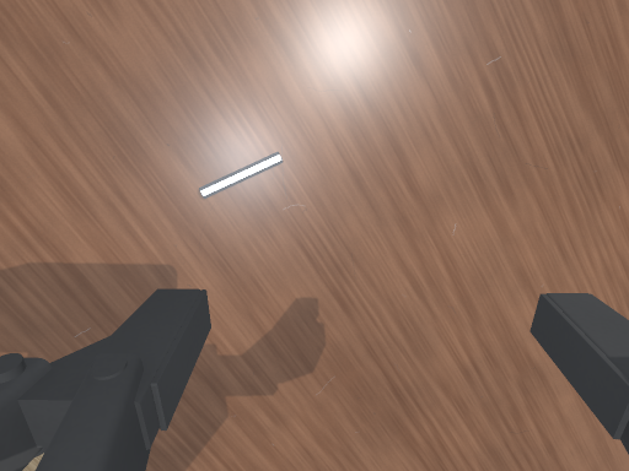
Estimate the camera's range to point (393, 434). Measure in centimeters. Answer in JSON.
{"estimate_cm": 22.9}

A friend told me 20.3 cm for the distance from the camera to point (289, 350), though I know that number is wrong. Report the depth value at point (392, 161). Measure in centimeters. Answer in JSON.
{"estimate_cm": 19.3}

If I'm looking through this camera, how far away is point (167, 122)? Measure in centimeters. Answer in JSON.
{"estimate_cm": 17.1}

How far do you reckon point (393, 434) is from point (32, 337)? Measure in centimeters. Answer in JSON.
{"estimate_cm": 19.8}

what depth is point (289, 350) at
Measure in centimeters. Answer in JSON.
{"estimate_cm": 20.5}

